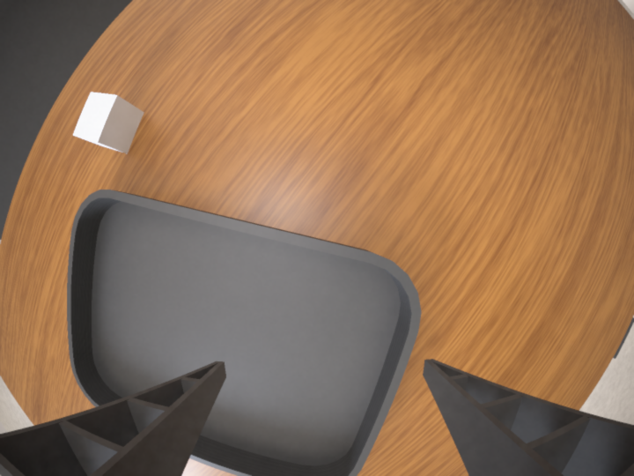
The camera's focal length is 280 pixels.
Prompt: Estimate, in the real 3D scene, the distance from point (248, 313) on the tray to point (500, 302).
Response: My estimate is 194 millimetres.

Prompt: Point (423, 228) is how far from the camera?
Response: About 187 millimetres from the camera.

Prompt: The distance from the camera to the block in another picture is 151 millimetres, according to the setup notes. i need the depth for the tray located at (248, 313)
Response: It's about 190 millimetres away.

